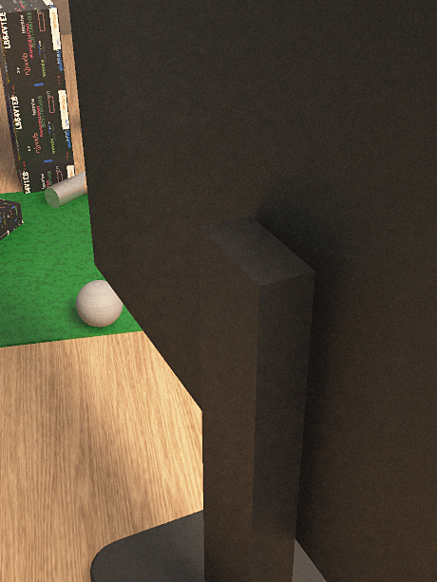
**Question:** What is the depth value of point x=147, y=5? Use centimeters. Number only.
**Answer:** 42.2

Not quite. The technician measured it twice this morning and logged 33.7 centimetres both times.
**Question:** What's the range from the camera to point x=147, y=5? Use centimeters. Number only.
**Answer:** 33.7

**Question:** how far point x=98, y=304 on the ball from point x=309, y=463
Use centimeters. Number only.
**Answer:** 33.1

